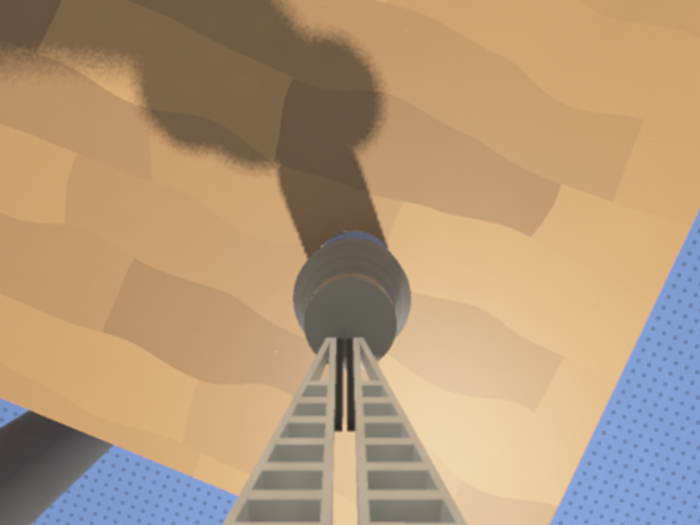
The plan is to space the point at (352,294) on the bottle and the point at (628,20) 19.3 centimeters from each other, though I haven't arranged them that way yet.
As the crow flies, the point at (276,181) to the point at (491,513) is 25.4 centimeters.
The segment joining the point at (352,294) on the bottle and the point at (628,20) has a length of 25.4 centimeters.
